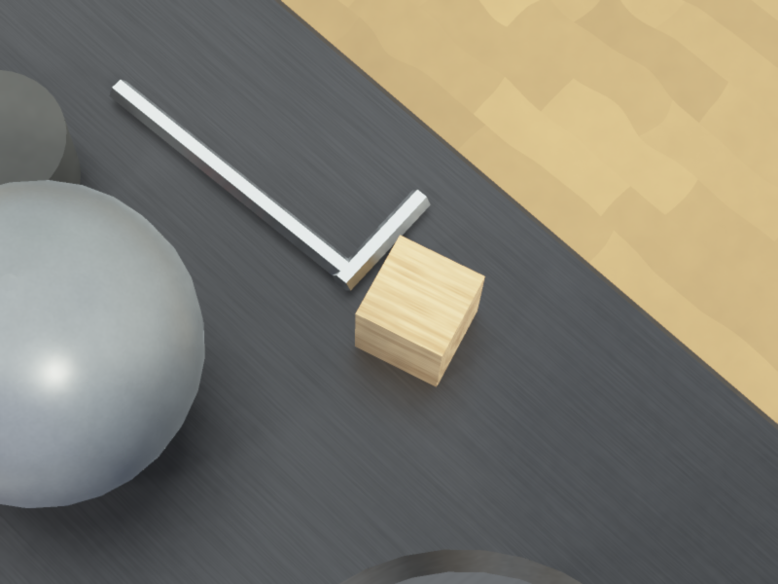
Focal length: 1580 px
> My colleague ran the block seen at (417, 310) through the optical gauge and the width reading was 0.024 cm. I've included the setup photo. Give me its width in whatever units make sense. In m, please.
I think there's been a mix-up: it looks like 0.024 metres, not 0.024 cm.
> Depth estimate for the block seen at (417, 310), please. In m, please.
0.341 metres
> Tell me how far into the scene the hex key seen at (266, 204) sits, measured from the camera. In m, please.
0.367 metres
